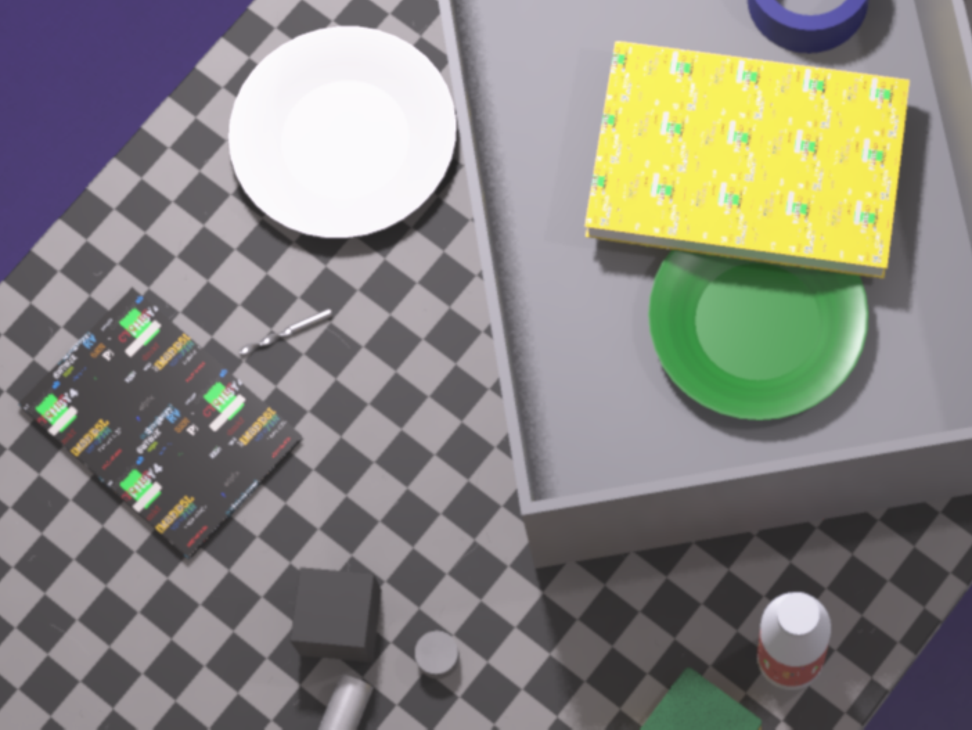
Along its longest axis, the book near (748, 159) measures 0.24 m.
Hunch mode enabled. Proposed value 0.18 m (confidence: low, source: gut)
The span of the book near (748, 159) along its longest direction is 0.24 m.
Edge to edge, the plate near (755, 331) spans 0.17 m.
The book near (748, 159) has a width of 0.17 m.
